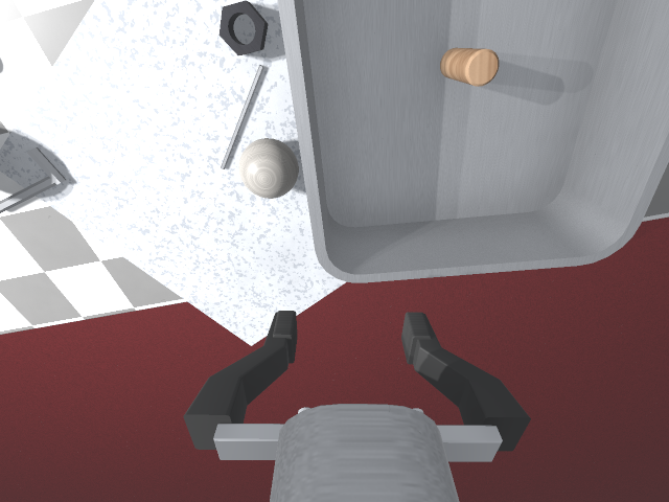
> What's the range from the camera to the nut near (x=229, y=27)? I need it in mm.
Roughly 204 mm
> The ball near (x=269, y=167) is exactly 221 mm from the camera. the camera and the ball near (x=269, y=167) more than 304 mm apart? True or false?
False
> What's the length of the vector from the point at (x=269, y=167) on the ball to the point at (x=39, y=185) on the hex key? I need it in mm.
Roughly 195 mm
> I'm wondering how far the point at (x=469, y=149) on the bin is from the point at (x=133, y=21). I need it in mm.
Roughly 247 mm
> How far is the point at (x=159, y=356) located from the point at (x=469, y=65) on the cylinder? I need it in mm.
Roughly 1974 mm
